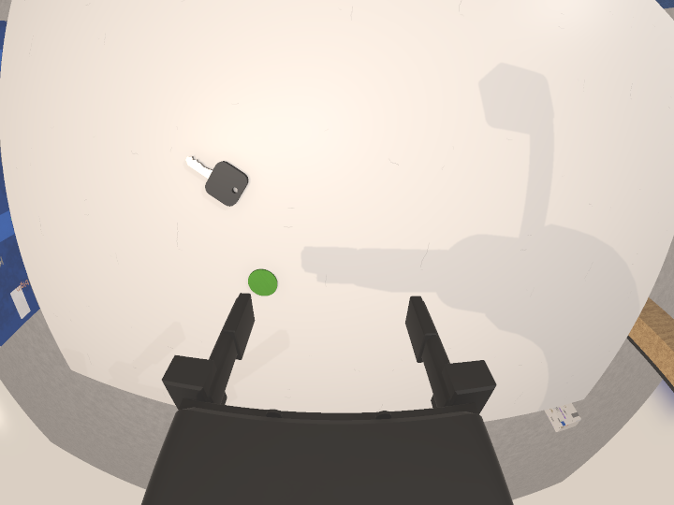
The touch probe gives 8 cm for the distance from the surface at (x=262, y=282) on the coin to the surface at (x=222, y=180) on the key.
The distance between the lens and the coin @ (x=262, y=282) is 21 cm.
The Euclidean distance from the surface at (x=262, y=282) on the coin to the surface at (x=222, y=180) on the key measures 8 cm.
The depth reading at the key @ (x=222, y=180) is 18 cm.
